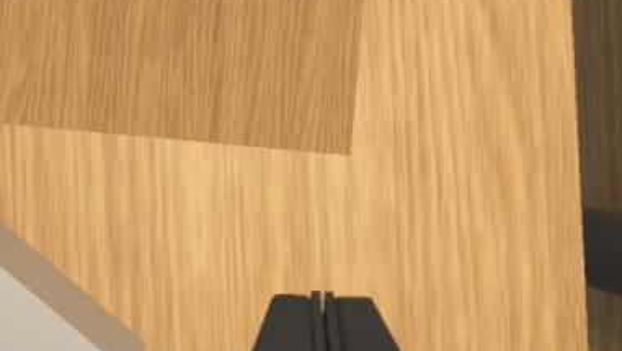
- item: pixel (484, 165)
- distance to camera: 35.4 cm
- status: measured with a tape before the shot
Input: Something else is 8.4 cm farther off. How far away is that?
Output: 43.8 cm
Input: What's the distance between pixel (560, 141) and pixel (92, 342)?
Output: around 23.4 cm
